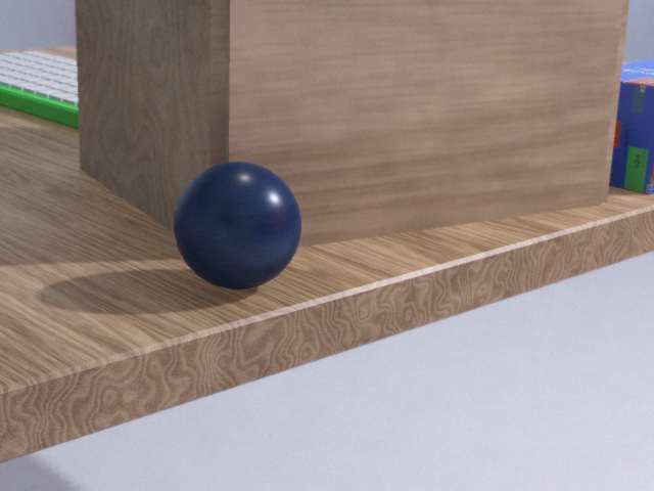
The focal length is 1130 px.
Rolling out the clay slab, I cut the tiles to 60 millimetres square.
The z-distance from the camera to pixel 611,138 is 666 millimetres.
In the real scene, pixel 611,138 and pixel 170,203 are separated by 264 millimetres, point to point.
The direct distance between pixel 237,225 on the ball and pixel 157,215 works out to 138 millimetres.
